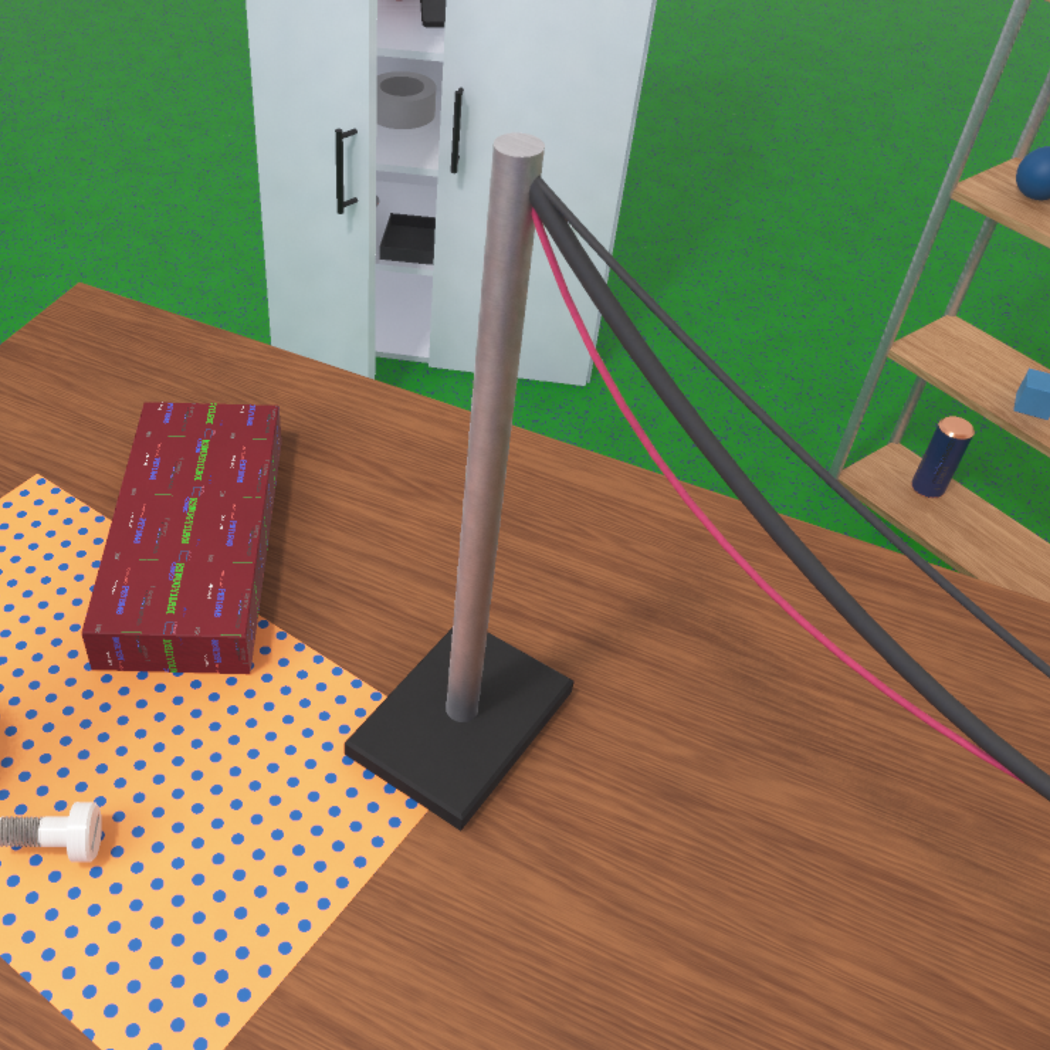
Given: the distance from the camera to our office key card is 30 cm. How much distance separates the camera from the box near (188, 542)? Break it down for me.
True size ≈ 10.0 cm
Edge pixels: (111, 527), (266, 548)
Apparent size = √((266 - 111)² + (548 - 527)²) = 156 px
Focal length ≈ 1140 px
Distance = focal length · true size / apparent size = 1140 · 10.0 / 156 = 73.1 cm
